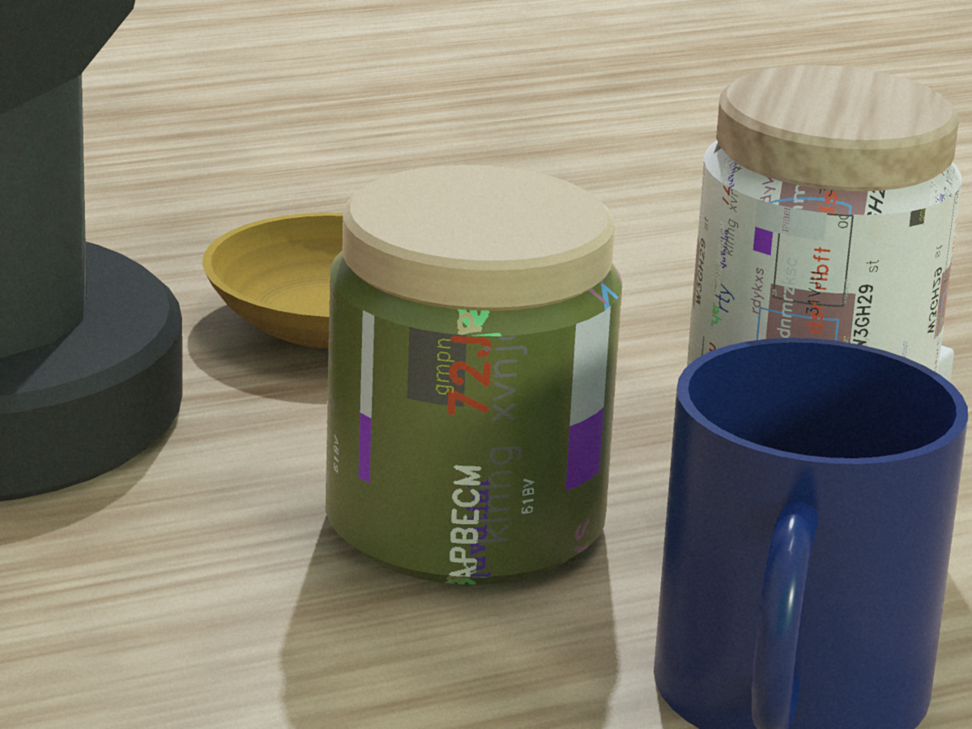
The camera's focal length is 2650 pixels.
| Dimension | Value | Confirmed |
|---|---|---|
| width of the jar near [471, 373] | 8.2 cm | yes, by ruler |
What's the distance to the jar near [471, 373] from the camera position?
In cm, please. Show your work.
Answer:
Actual size = 8.2 cm (as stated)
Endpoints: (328, 372), (615, 377)
Size in pixels = √((615 − 328)² + (377 − 372)²) = 287 px
Depth = focal length × actual size ÷ size in pixels = 2650 × 8.2 ÷ 287 = 75.7 cm
